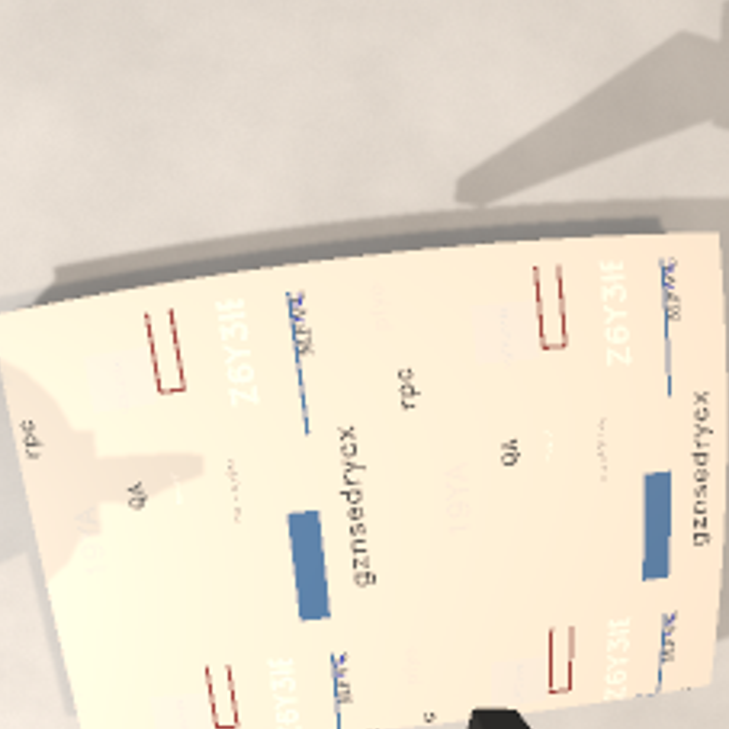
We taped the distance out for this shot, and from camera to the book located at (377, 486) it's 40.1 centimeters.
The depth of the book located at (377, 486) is 40.1 centimeters.
